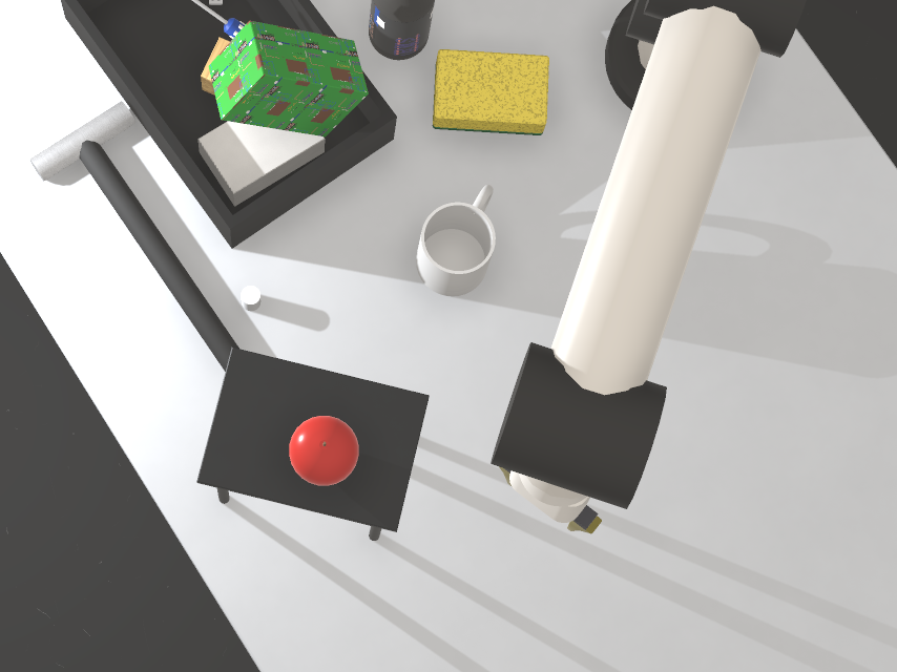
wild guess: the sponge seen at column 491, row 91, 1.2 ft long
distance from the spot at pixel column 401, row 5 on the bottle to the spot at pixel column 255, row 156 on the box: 0.7 ft.
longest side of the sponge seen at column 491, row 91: 0.4 ft.
